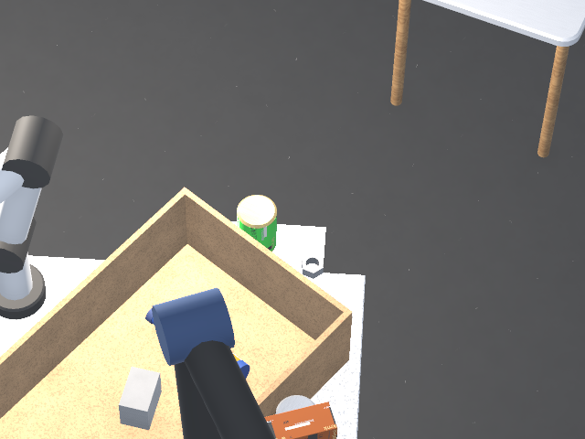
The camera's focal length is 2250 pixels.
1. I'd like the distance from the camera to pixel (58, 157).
5.38 m.
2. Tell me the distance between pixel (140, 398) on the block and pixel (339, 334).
0.37 m.
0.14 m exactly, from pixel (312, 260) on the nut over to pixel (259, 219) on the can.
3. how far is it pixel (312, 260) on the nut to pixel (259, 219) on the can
0.14 m.
